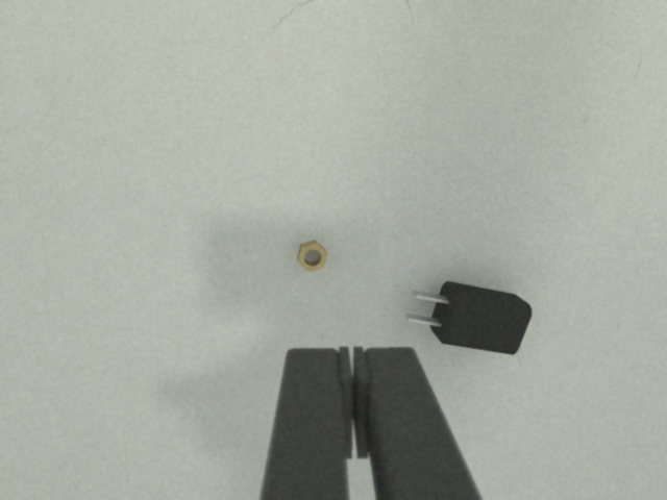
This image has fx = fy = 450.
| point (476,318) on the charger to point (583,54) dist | 13 centimeters |
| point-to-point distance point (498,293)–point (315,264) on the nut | 10 centimeters |
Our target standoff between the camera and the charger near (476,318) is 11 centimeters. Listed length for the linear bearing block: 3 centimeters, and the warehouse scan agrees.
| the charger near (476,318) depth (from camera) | 22 centimeters |
